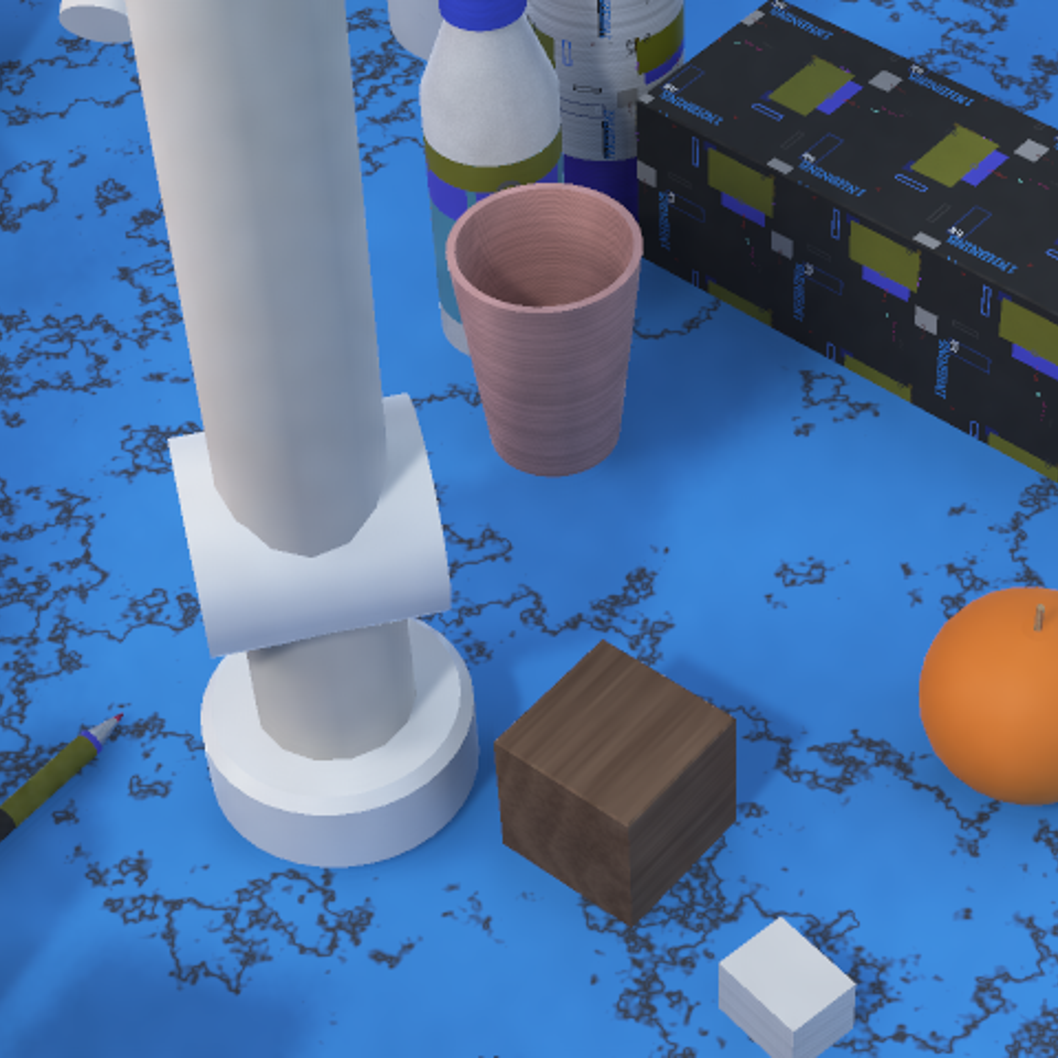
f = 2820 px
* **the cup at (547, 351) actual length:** 0.101 m
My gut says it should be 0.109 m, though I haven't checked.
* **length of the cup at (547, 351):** 0.101 m
